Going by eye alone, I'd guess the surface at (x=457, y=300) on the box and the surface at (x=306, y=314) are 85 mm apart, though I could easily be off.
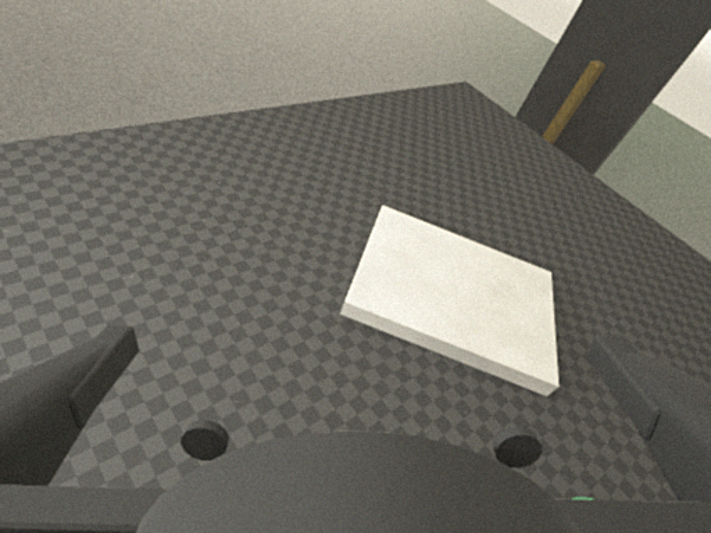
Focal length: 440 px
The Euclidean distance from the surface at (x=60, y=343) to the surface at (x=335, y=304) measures 231 mm.
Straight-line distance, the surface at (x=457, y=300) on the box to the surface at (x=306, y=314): 157 mm.
